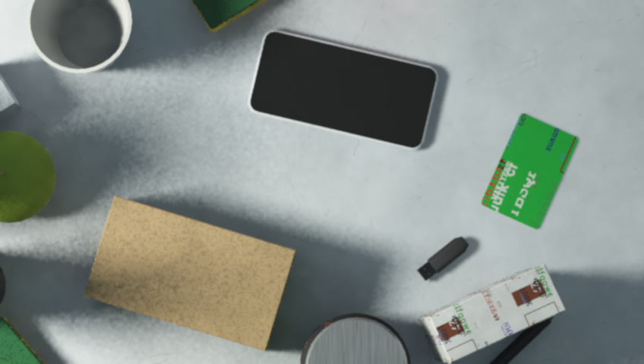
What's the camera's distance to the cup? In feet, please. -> approx. 6.4 ft
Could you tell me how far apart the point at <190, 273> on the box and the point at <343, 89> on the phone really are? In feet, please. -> approx. 0.7 ft
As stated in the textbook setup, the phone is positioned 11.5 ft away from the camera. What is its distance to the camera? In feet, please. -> 11.5 ft
